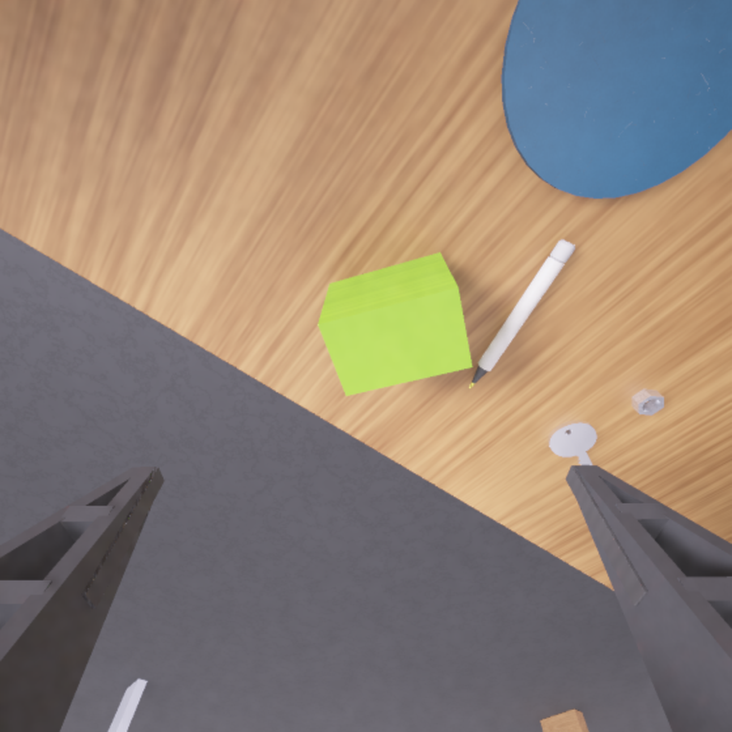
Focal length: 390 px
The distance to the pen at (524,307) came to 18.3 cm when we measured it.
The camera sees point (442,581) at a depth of 153.5 cm.
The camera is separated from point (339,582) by 155.5 cm.
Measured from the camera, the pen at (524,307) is 18.3 cm away.
